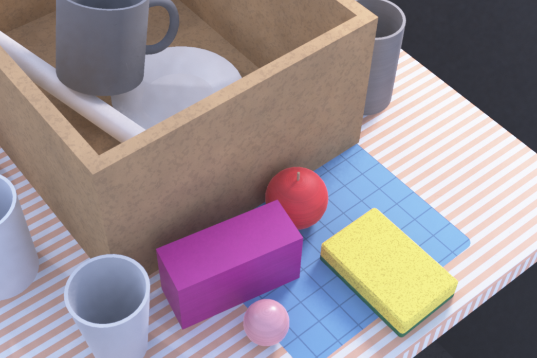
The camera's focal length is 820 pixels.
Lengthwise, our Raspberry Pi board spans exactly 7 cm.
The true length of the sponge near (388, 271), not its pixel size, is 11 cm.
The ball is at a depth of 69 cm.
